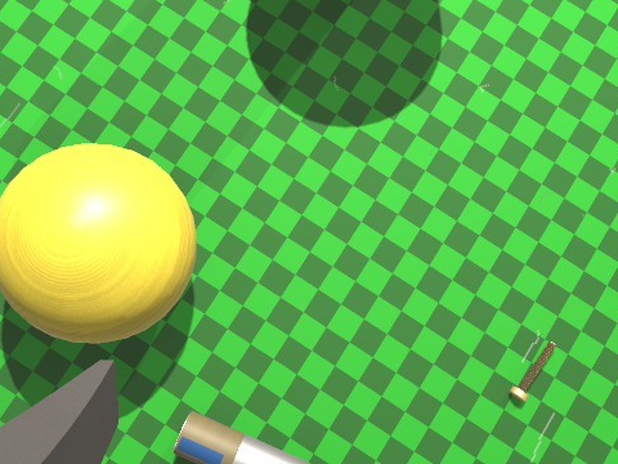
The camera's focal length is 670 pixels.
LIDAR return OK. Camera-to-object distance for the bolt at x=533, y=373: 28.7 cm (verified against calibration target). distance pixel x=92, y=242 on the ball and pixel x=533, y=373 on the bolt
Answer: 18.8 cm.
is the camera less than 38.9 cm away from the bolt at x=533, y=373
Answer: Yes.
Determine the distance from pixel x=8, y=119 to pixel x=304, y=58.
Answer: 13.4 cm.
